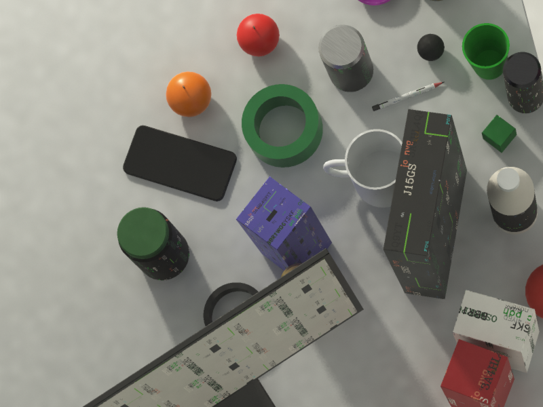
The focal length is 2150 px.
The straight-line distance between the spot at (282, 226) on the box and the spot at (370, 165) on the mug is 0.27 metres.
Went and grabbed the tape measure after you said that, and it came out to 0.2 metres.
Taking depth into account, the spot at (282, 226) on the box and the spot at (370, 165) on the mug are 0.2 metres apart.
